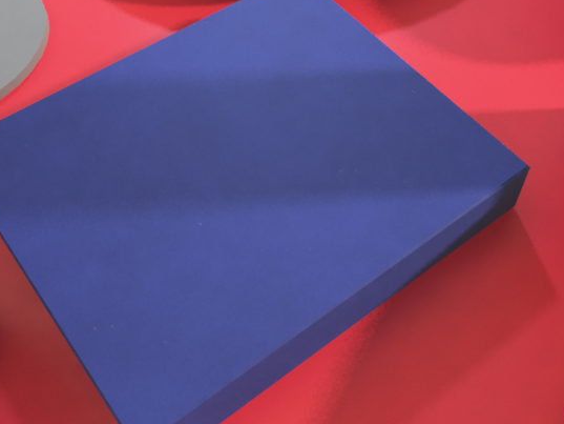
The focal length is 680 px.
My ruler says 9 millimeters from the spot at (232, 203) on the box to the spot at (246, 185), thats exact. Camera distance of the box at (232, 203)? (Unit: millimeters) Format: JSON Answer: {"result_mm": 247}
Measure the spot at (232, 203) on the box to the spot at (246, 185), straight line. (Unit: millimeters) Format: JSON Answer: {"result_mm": 9}
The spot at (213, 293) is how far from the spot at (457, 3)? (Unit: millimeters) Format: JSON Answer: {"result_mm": 205}
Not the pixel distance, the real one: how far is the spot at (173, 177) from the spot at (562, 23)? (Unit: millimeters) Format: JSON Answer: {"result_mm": 207}
